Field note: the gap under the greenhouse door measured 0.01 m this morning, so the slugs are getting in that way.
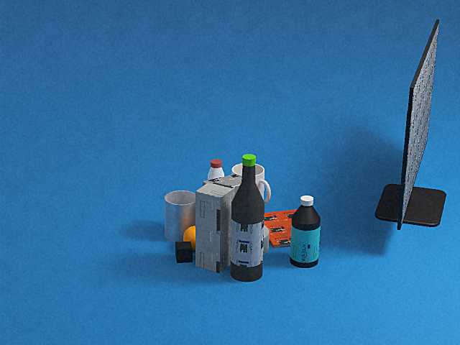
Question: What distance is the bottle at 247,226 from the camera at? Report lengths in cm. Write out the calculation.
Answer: Actual span ≈ 30.6 cm
Edge pixels: (245, 281), (249, 154)
Span in the image = sqrt((249 - 245)^2 + (281 - 154)^2) = 127 px
Focal length ≈ 1030 px
Depth = focal length * actual span / span in the image = 1030 * 30.6 / 127 = 248.2 cm
